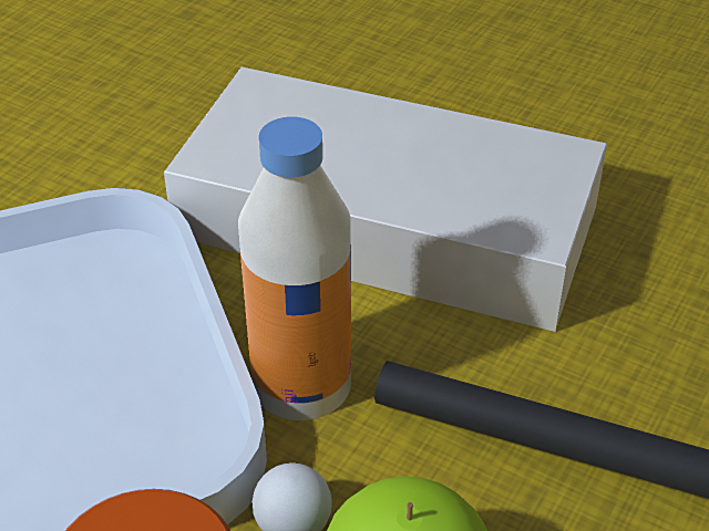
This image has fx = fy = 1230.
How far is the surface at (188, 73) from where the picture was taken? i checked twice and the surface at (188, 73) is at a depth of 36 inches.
36 inches.

